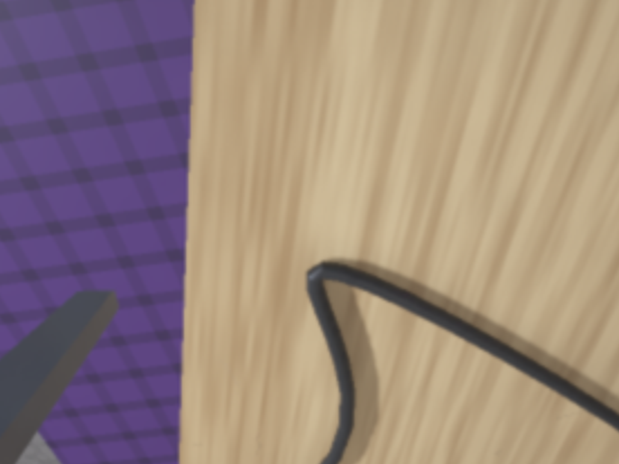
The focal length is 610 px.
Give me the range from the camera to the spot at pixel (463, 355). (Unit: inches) 8 in
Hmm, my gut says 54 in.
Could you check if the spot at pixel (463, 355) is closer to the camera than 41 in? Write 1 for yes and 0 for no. 1
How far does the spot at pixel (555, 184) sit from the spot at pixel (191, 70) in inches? 4 in
